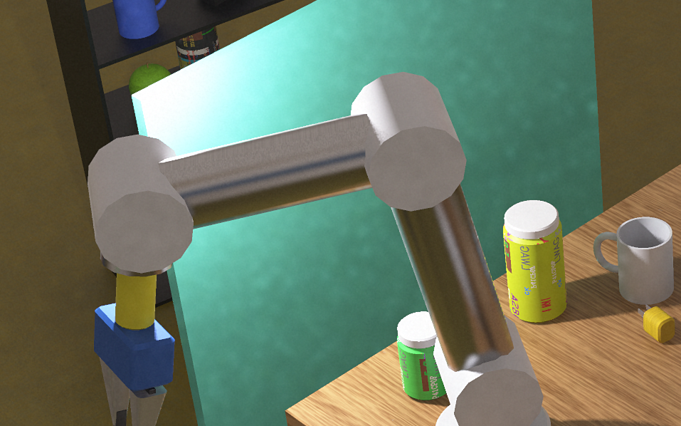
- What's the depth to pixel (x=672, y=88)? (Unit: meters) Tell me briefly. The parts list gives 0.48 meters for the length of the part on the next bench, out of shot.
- I'd say 4.5 meters.
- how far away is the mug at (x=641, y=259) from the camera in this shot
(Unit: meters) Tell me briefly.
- I'd say 2.8 meters.
